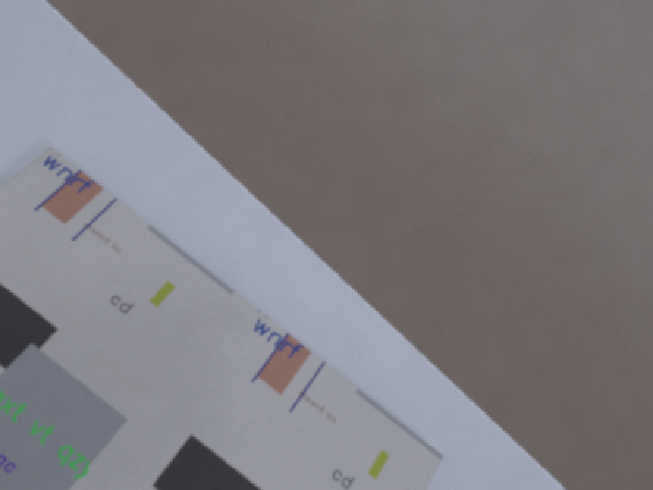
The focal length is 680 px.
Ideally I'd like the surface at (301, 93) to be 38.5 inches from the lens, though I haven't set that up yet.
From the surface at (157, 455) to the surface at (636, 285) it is 21.8 inches.
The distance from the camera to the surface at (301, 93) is 29.9 inches.
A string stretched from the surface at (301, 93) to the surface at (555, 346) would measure 15.6 inches.
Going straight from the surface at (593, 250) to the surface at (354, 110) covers 10.8 inches.
